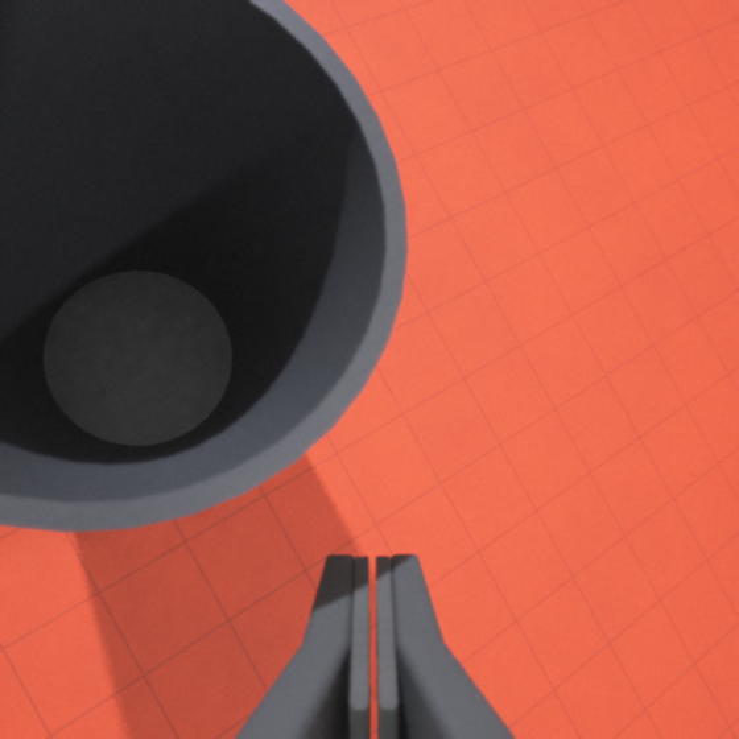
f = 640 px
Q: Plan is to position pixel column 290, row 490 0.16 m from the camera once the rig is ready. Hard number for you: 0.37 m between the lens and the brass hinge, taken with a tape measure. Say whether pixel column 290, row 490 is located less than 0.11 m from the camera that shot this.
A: Nope.
